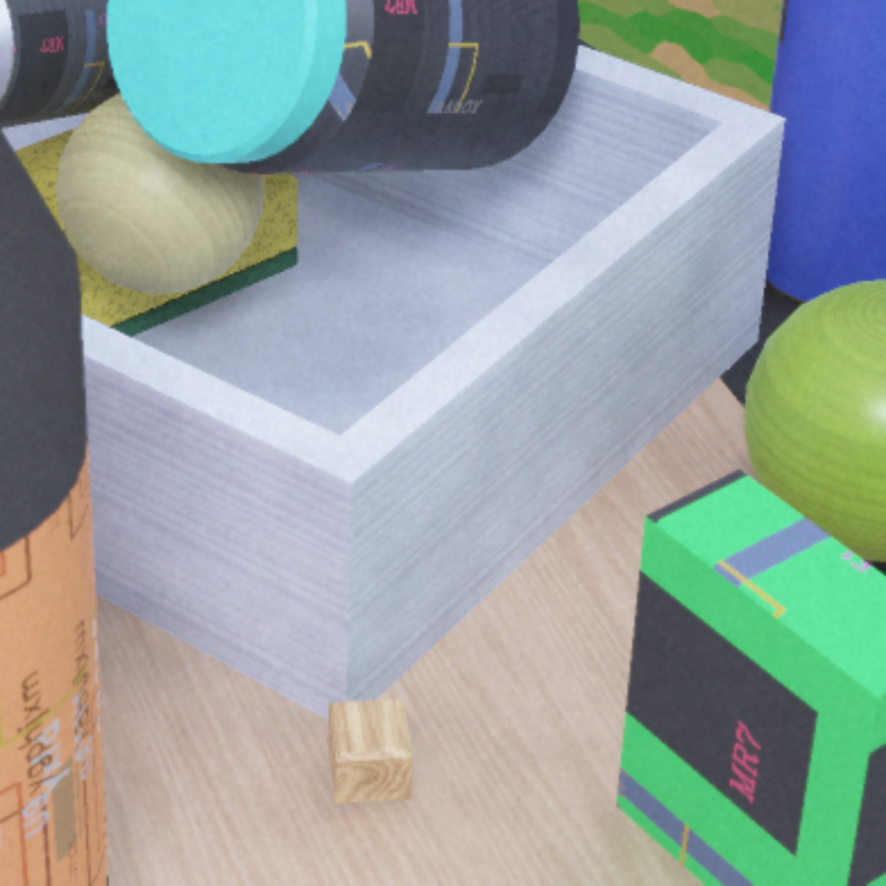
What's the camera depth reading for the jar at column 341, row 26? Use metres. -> 0.648 m
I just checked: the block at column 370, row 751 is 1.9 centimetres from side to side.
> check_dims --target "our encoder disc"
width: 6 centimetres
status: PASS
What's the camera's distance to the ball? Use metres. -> 0.711 m
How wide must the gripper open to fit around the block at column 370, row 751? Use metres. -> 0.019 m
